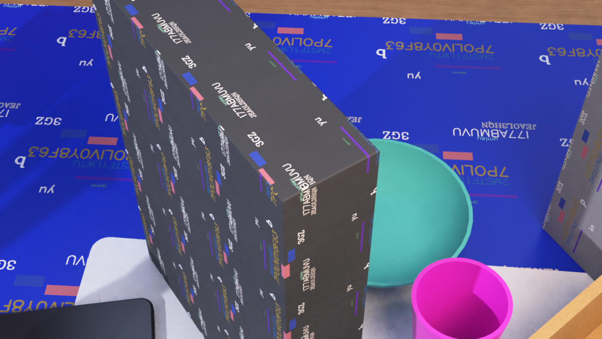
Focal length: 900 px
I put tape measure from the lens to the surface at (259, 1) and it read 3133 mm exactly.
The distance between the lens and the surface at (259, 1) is 3133 mm.
